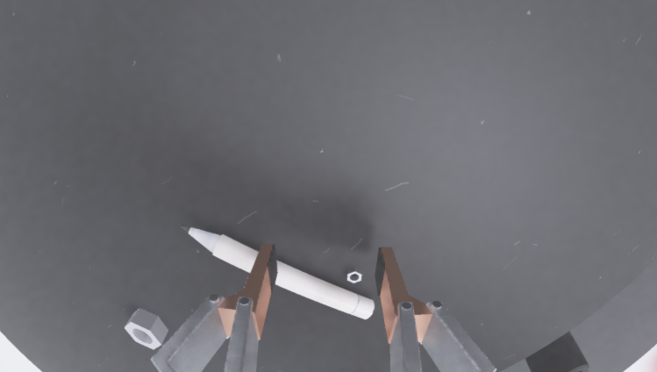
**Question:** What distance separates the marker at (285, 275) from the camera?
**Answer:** approximately 19.3 centimeters

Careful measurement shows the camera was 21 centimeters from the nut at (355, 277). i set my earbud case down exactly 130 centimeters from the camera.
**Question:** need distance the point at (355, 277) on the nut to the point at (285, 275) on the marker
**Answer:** approximately 5.1 centimeters

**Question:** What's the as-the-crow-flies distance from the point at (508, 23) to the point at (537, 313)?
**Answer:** approximately 26.8 centimeters

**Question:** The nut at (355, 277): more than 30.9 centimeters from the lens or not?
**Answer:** no

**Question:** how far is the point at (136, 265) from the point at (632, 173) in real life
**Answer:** approximately 44.7 centimeters

